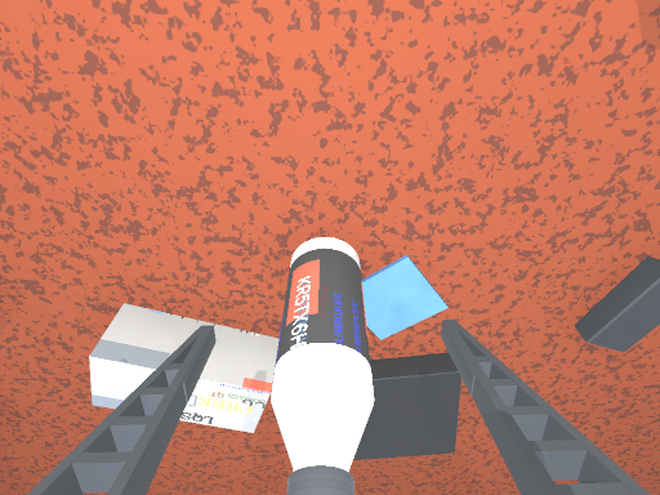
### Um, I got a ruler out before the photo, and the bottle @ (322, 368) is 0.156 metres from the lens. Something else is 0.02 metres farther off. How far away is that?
0.176 metres

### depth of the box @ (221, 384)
0.25 metres

